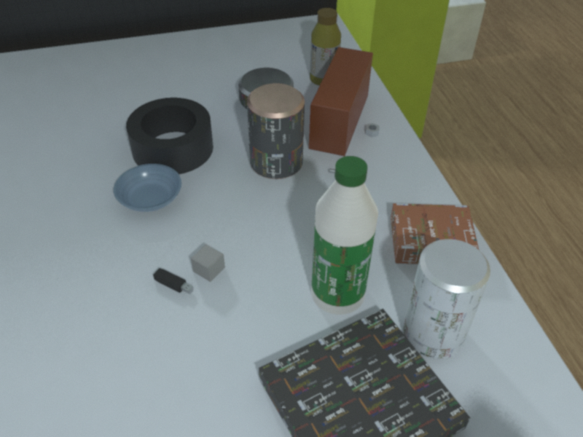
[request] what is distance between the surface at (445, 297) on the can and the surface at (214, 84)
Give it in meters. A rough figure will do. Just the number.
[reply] 0.58
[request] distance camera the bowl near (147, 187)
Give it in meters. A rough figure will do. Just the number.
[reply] 0.82
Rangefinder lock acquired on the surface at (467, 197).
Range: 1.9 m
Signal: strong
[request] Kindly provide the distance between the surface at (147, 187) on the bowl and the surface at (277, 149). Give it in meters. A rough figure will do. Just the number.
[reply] 0.18
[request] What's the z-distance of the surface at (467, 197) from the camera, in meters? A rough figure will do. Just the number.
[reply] 1.9
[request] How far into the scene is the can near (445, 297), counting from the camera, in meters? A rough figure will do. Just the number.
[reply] 0.55
